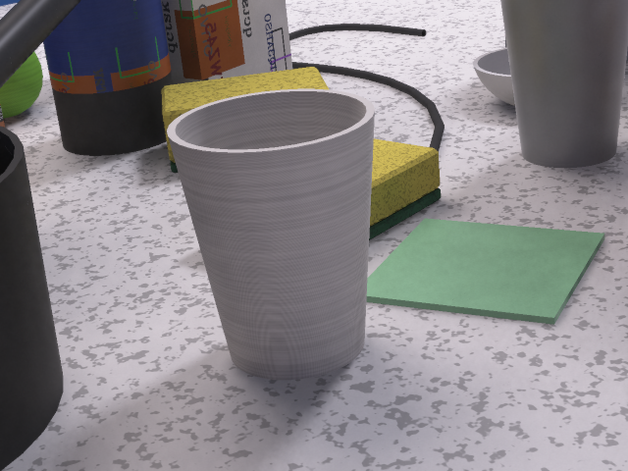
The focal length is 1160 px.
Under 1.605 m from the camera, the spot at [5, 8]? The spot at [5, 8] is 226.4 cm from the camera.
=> no
